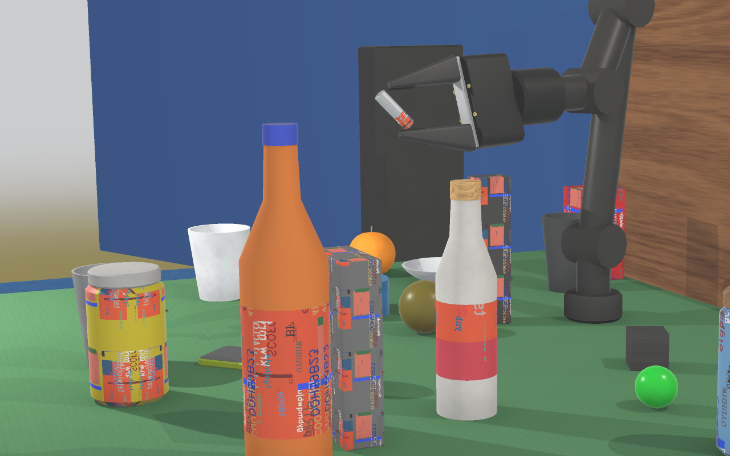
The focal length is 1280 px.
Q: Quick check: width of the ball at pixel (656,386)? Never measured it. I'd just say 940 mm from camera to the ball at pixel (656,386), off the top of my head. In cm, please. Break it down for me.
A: Depth: about 125.9 cm
Endpoints: (635, 386), (677, 386)
Size in the image = 677 - 635 = 42 px
True size = depth * size in the image / focal length = 125.9 * 42 / 1280 = 4.1 cm
